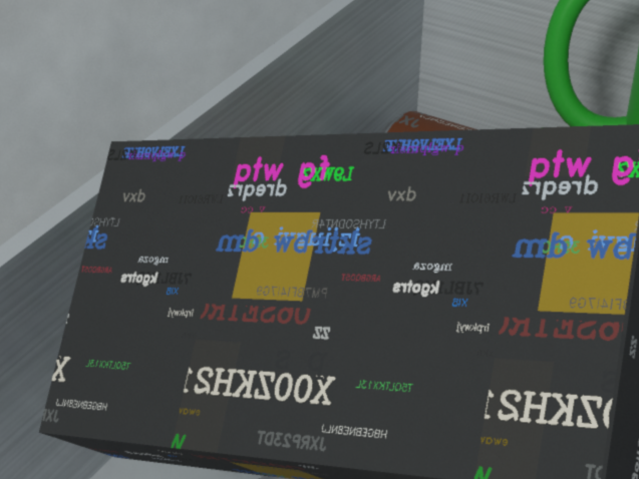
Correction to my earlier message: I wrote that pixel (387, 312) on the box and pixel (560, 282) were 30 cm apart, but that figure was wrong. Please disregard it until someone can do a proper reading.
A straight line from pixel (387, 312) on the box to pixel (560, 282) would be 5 cm long.
